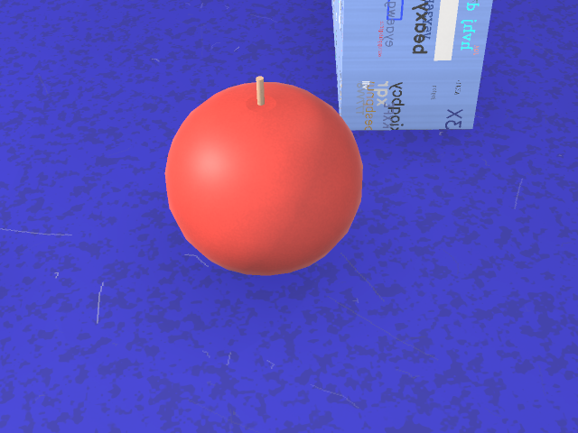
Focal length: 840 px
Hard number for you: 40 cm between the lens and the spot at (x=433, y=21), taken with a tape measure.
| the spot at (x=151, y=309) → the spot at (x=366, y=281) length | 9.2 cm |
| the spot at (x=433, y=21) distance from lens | 40 cm |
